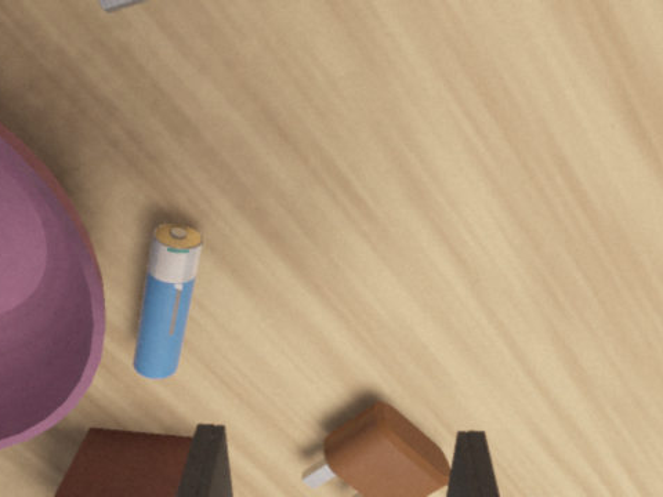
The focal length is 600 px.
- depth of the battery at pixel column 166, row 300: 18 centimetres
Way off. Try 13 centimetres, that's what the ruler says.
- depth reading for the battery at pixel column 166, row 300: 13 centimetres
